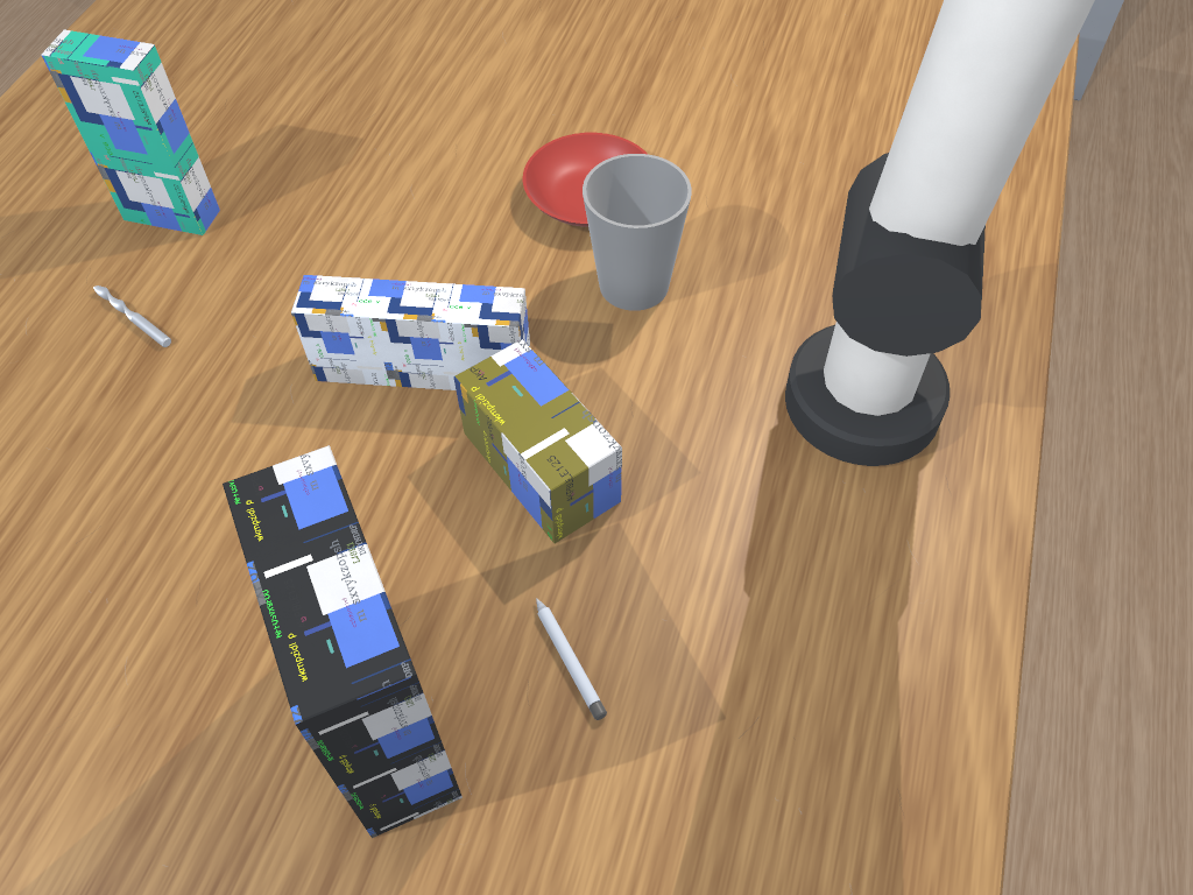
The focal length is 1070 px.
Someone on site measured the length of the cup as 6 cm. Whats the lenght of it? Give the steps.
Actual span ≈ 6.0 cm (given)
Answer: 6.0 cm
